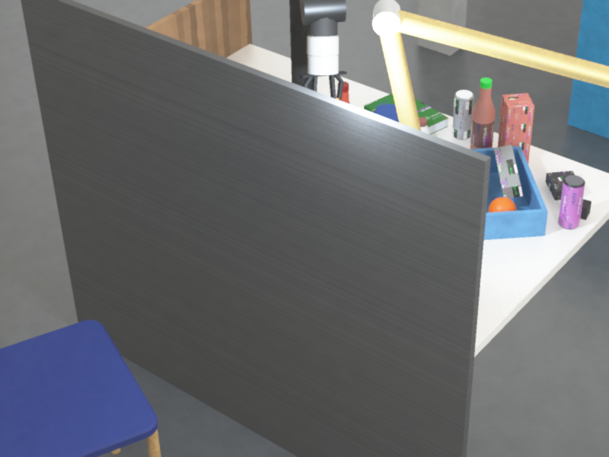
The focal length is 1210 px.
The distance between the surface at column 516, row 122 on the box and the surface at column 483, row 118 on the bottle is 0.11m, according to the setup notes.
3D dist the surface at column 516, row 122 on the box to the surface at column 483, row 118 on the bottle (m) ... 0.11
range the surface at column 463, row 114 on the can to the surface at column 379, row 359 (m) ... 0.98
